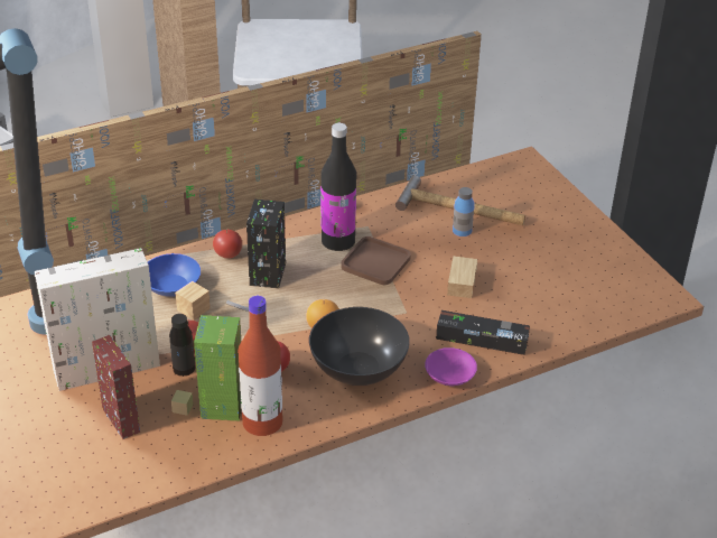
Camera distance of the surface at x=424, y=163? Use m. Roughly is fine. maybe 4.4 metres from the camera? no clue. 3.4 metres
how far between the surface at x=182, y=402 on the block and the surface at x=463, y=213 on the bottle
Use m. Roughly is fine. 0.8 metres
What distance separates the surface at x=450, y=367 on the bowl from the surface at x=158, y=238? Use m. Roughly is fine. 1 metre
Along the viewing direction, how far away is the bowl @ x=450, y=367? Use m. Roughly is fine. 2.5 metres
